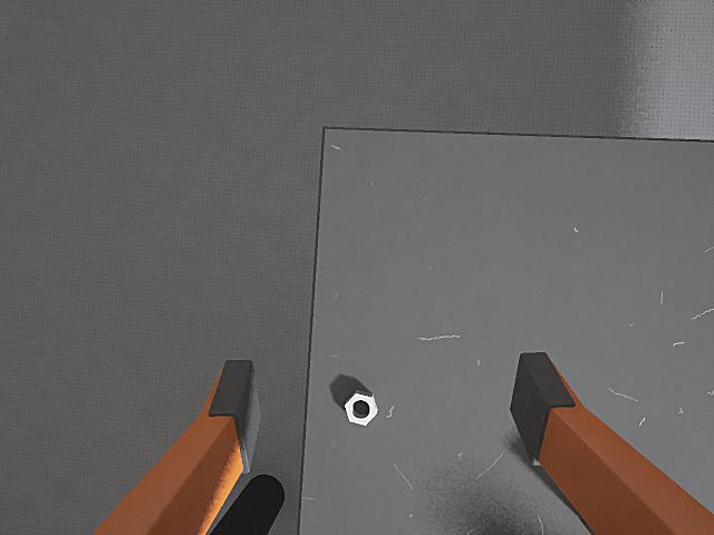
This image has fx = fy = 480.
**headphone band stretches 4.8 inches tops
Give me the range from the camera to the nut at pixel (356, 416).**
About 10.7 inches from the camera.

